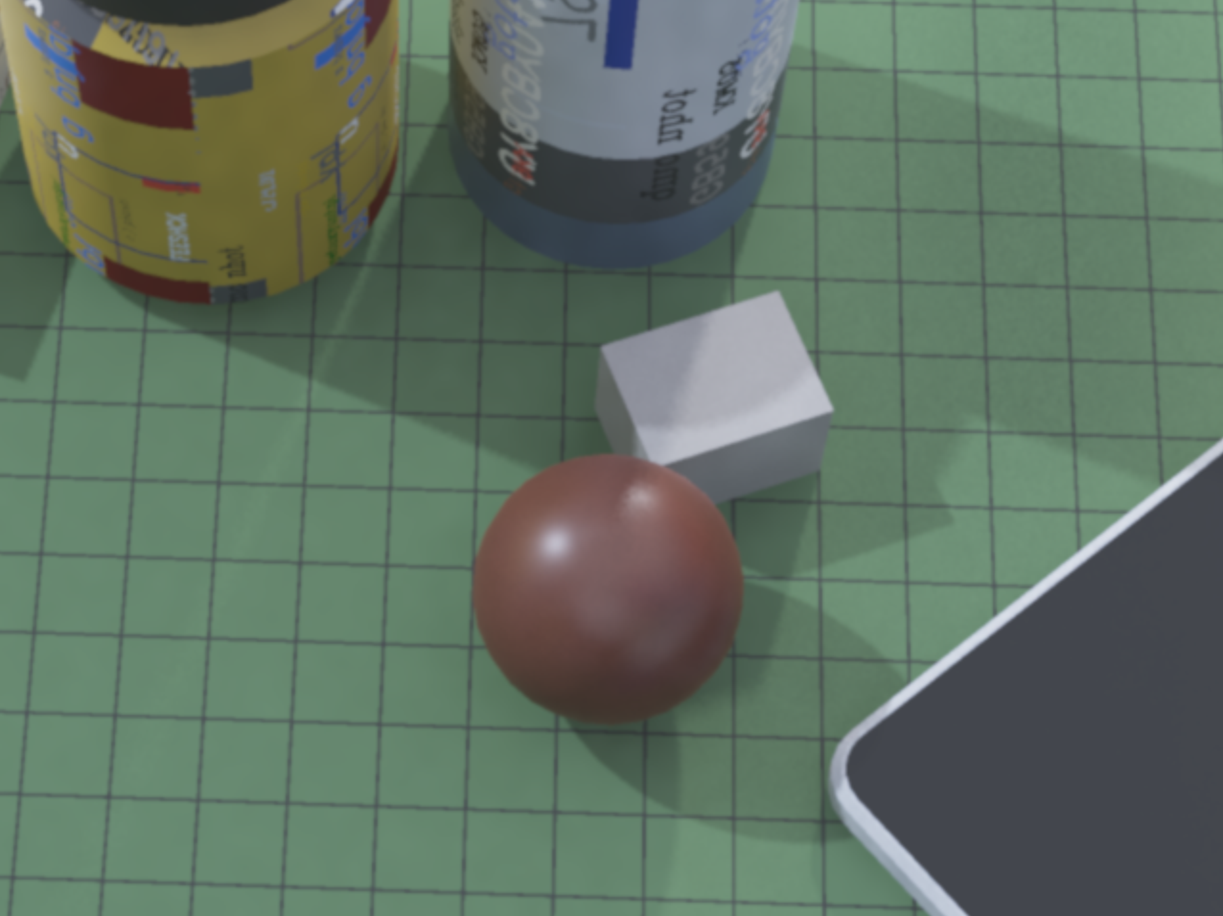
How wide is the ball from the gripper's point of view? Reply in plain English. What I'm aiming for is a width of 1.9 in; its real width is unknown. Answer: Approximately 1.6 in.
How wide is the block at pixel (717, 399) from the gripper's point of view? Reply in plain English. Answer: My estimate is 1.4 in.
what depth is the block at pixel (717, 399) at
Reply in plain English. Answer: It's 23.2 in away.
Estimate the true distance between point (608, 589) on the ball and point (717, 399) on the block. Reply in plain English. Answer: That's roughly 2 in.
